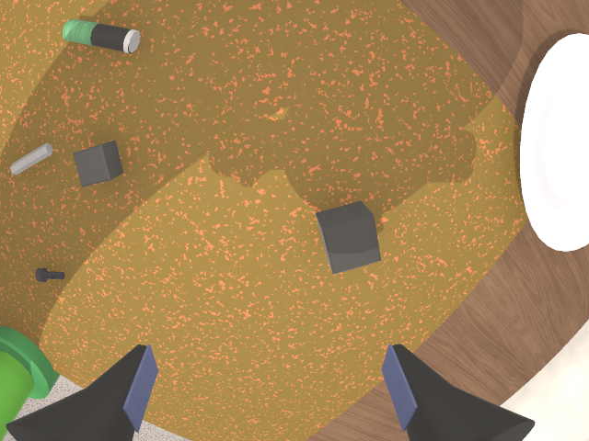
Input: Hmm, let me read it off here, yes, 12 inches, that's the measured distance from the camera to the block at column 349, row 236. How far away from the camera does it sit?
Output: 12 inches.
